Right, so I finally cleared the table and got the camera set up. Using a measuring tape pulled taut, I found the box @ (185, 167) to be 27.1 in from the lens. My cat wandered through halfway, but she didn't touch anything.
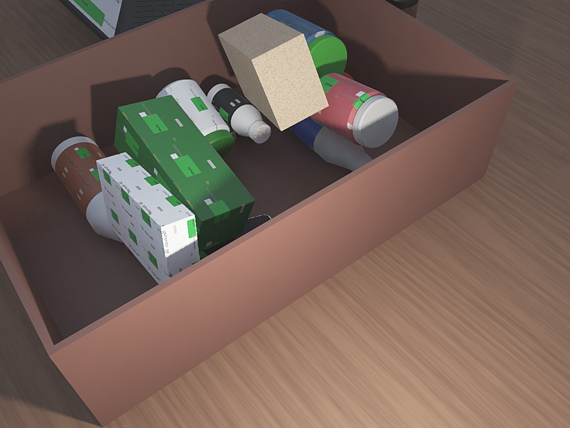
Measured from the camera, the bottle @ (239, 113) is 32.2 in away.
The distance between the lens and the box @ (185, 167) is 27.1 in.
